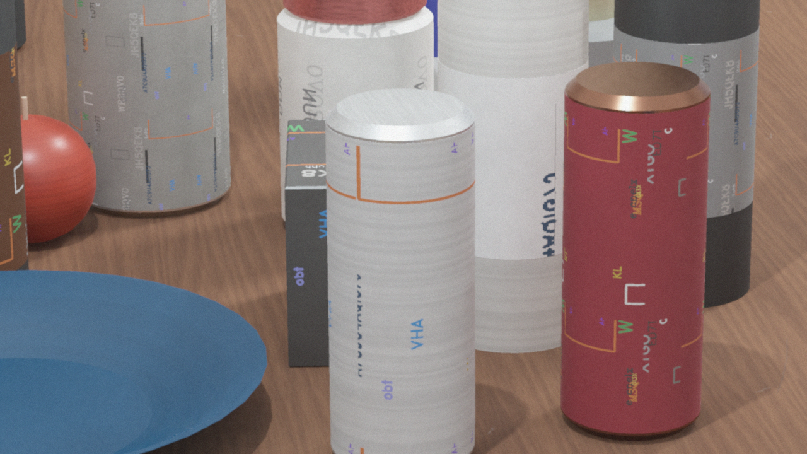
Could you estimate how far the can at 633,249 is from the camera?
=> 101.2 cm
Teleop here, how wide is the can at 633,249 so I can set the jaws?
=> 5.2 cm
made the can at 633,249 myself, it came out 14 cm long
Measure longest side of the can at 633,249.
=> 14 cm
